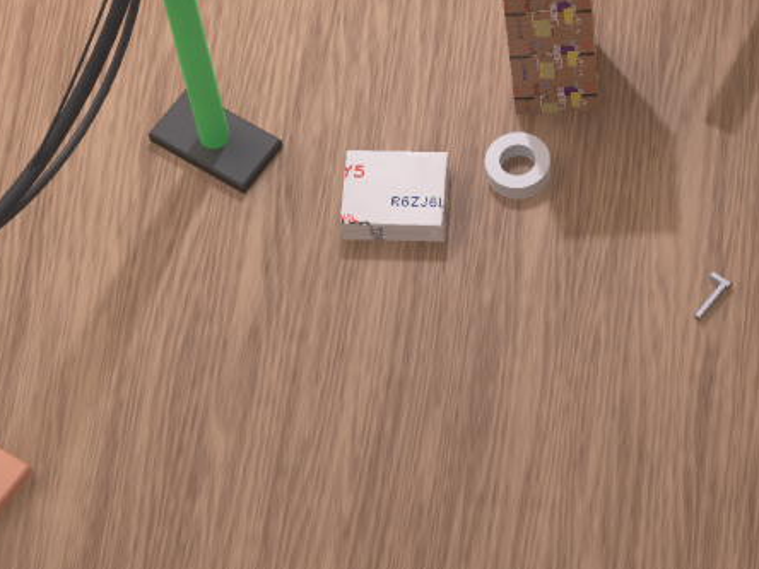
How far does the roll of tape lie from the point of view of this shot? about 10.5 feet
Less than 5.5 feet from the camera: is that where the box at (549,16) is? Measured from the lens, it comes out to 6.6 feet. no
